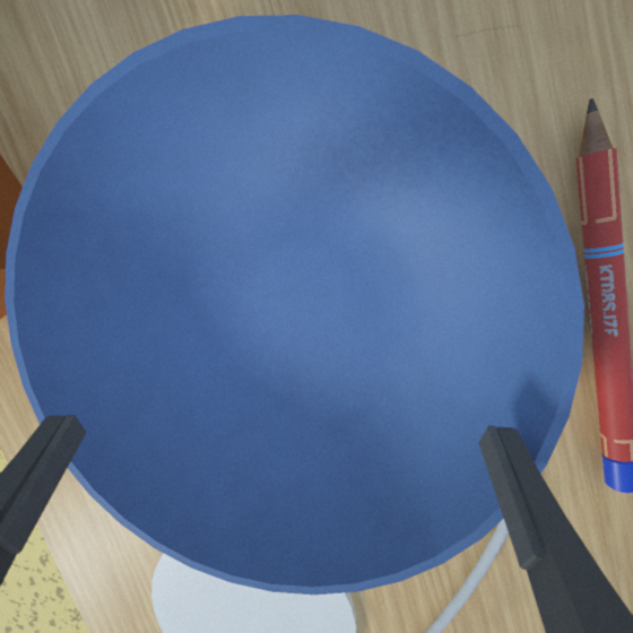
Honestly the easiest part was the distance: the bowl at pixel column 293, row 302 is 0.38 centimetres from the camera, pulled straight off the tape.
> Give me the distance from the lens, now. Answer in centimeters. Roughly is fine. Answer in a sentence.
Roughly 13 centimetres. The 0.38 centimetres figure must have the wrong number or unit.
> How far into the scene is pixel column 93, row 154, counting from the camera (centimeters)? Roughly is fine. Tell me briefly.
11 centimetres from the camera.
